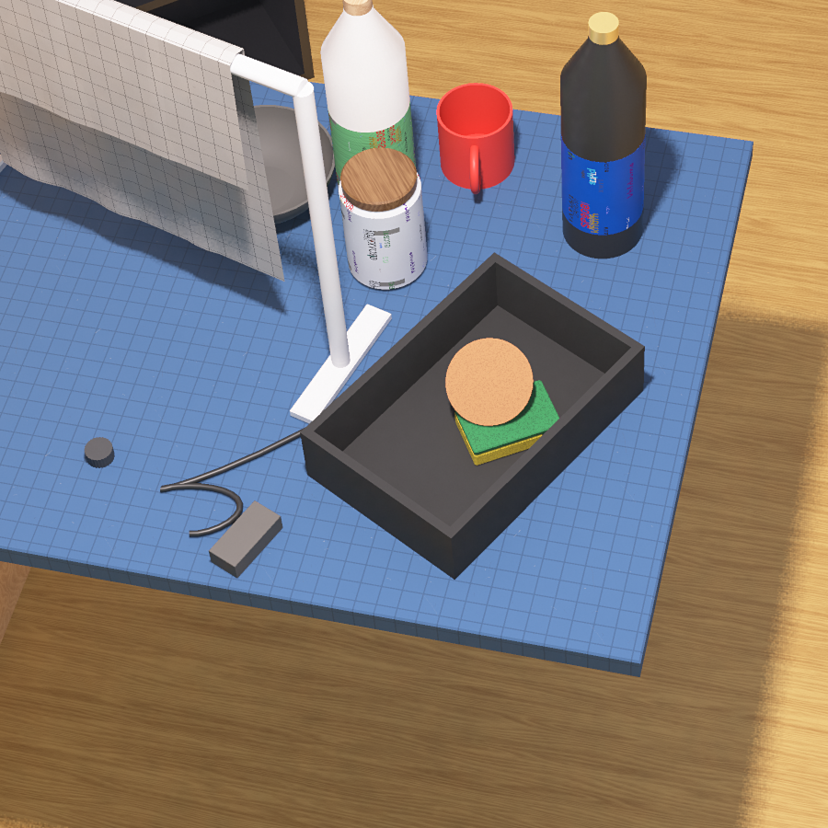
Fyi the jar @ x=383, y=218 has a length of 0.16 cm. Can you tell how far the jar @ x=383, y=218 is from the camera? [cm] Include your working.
0.16 cm can't be right, so I'll go by the picture.
Physical size ~ 15.5 cm
Opposite edges: (375, 148), (389, 288)
Apparent size = sqrt((389 - 375)**2 + (288 - 148)**2) = 141 px
Focal length ~ 2350 px
Depth = focal length * physical size / apparent size = 2350 * 15.5 / 141 = 258.3 cm
